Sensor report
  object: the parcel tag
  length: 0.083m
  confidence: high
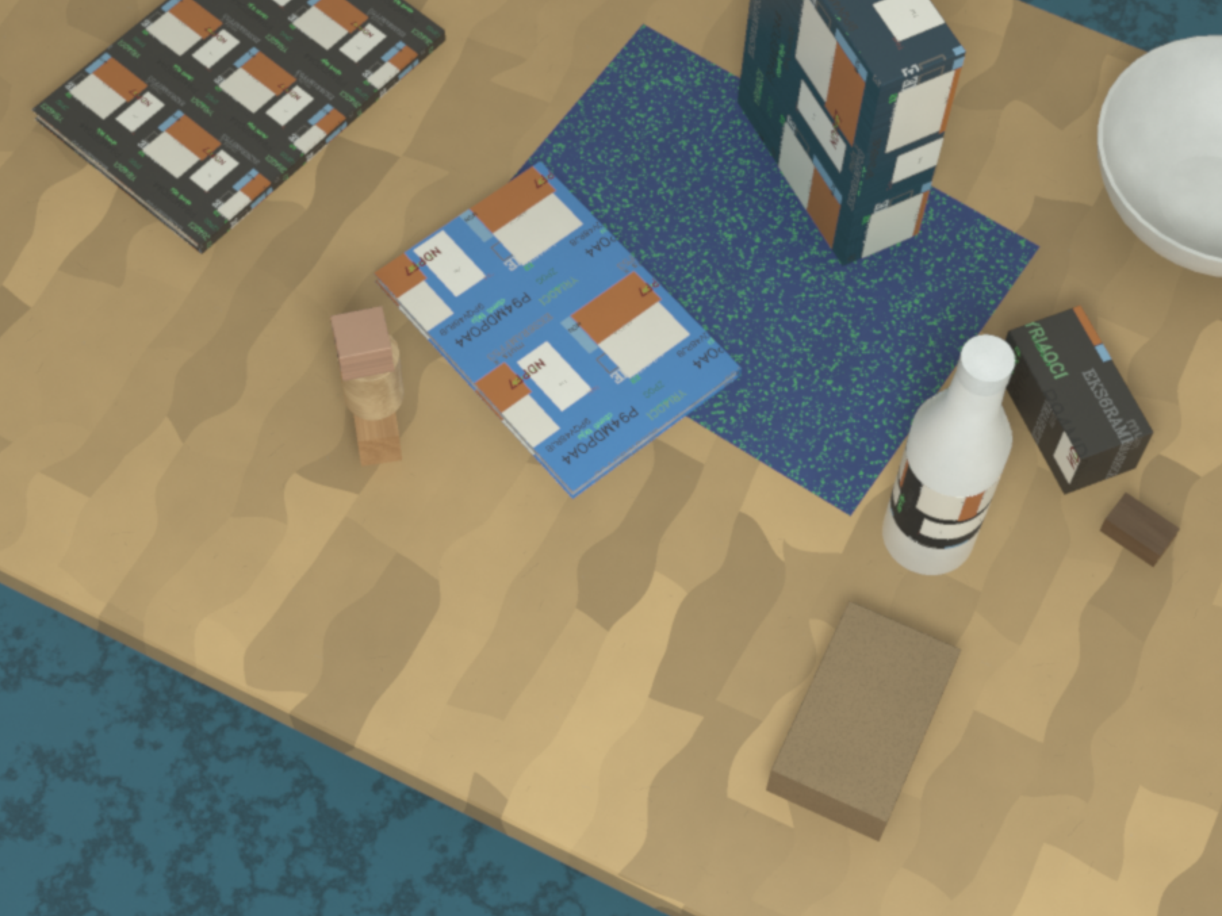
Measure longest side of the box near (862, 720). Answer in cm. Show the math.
Distance from the camera ~ 141.1 cm
Edges: (821, 815), (903, 625)
Span in pixels = sqrt((903 - 821)**2 + (815 - 625)**2) = 207 px
Focal length ~ 2320 px
Physical span = distance from the camera * span in pixels / focal length = 141.1 * 207 / 2320 = 12.6 cm
